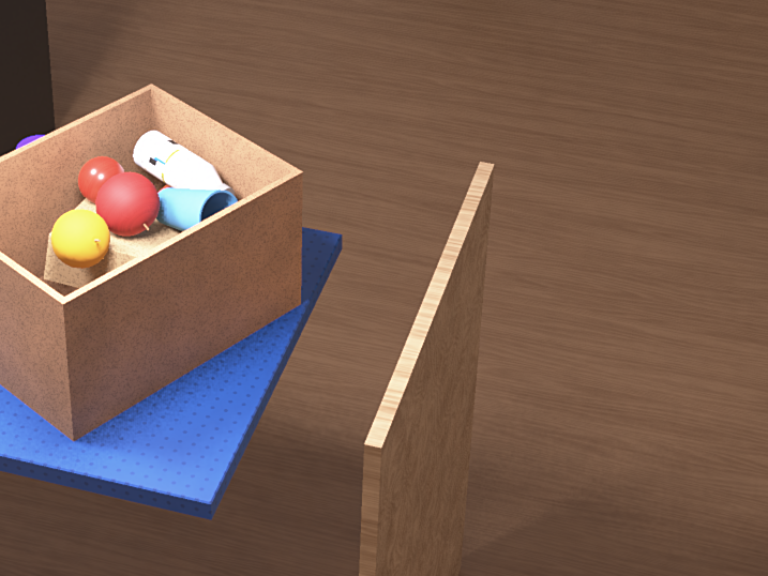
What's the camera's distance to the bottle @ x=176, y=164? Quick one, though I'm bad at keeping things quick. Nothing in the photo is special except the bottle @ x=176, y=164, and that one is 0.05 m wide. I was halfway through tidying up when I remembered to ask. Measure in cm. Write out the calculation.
Actual span = 5.0 cm (as stated)
Opposite edges: (173, 188), (194, 154)
Span in the image = sqrt((194 - 173)**2 + (188 - 154)**2) = 40 px
Focal length ~ 1920 px
Distance from the camera = focal length * actual span / span in the image = 1920 * 5.0 / 40 = 240.0 cm
